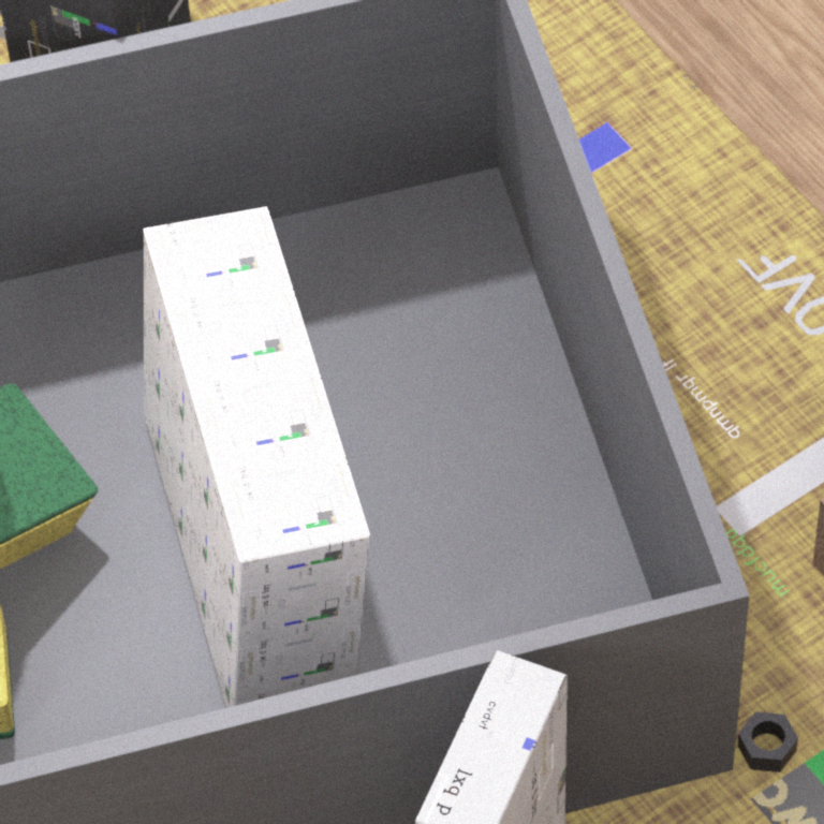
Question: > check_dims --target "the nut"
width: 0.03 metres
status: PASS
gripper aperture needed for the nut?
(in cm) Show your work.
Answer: Actual size: about 3.0 cm (as stated)
There's nothing to calculate: the width is 3.0 cm.
